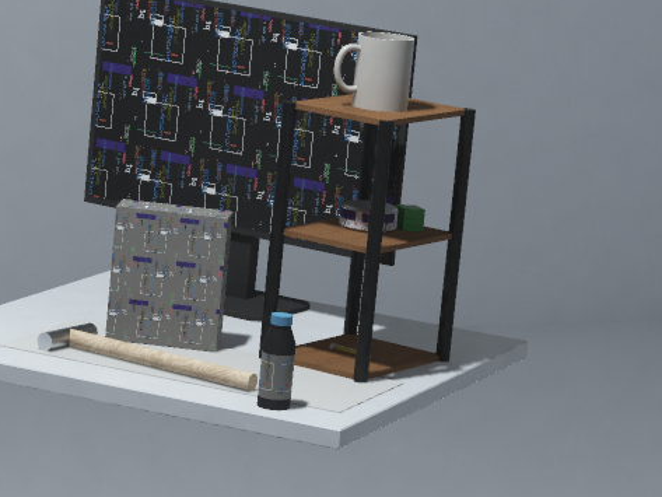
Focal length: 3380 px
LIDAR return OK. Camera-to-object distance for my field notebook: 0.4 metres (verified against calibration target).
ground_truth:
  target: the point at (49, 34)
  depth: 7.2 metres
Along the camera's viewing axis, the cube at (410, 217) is 4.5 metres out.
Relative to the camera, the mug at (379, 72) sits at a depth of 4.4 metres.
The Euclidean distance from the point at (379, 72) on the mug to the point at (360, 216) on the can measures 0.2 metres.
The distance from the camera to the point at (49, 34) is 7.2 metres.
